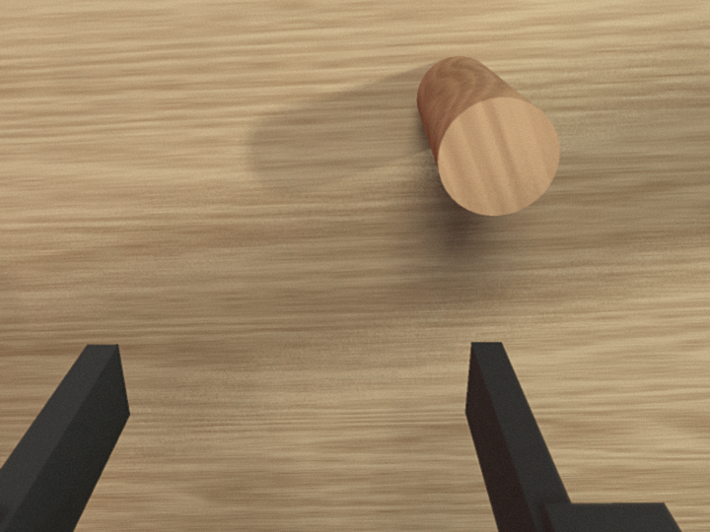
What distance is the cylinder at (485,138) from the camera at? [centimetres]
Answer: 12.9 cm
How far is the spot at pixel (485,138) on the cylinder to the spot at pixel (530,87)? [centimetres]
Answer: 7.6 cm
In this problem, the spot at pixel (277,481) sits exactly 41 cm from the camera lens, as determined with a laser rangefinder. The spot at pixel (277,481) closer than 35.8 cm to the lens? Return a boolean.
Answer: false
